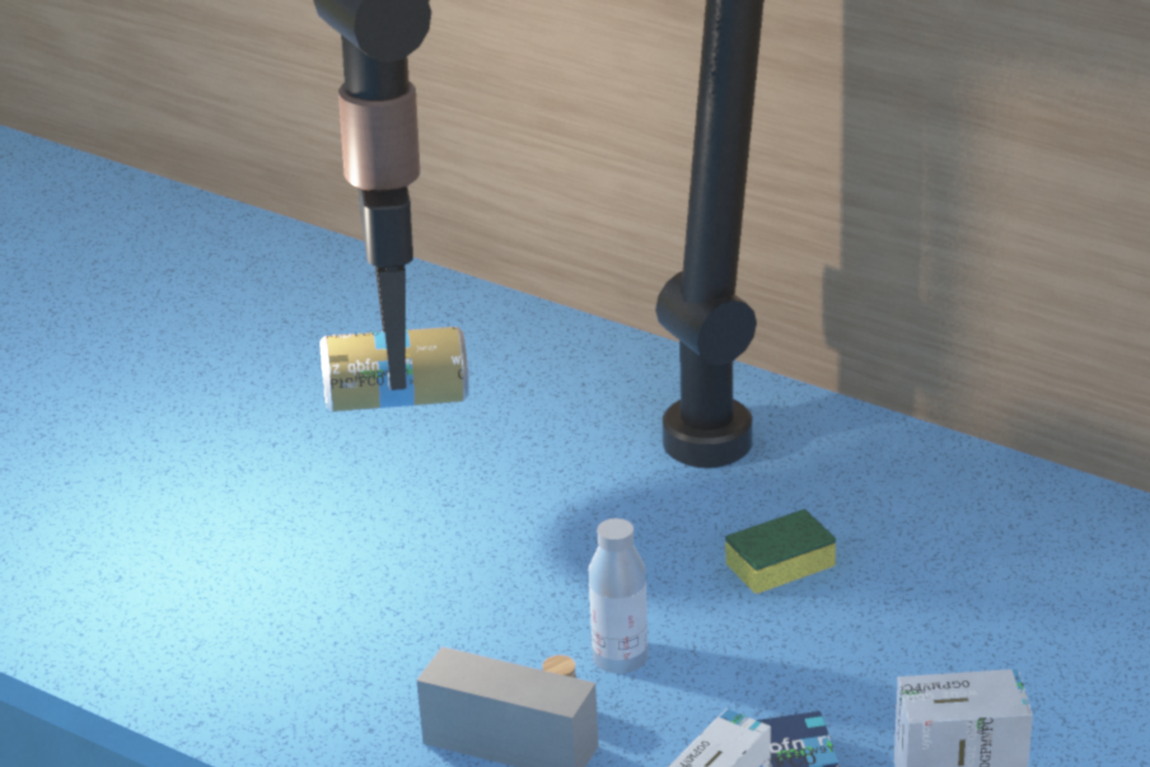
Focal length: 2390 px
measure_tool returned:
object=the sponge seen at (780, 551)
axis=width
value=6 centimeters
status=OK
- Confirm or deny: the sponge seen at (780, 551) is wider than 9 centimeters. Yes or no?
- No
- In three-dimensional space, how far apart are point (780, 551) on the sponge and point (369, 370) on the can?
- ~39 centimeters
